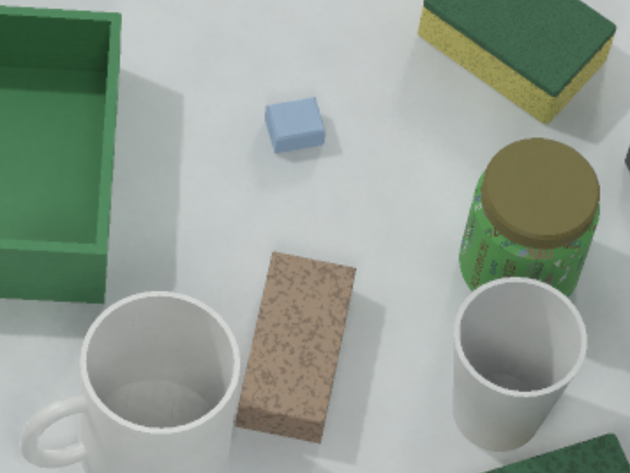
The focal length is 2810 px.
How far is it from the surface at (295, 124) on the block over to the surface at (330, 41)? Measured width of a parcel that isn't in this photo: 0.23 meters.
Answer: ~0.08 meters
